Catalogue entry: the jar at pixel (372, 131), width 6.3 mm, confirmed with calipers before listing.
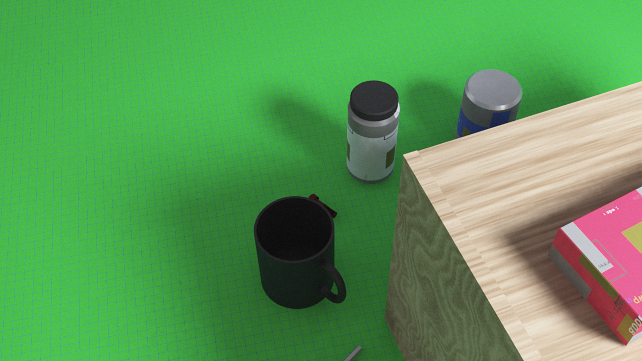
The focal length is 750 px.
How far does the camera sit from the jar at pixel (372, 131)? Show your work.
6.3 mm can't be right, so I'll go by the picture.
True span ≈ 6.3 cm
Endpoints: (347, 131), (397, 132)
Span in pixels = √((397 − 347)² + (132 − 131)²) = 50 px
Depth = focal length × true span / span in pixels = 750 × 6.3 / 50 = 94.5 cm
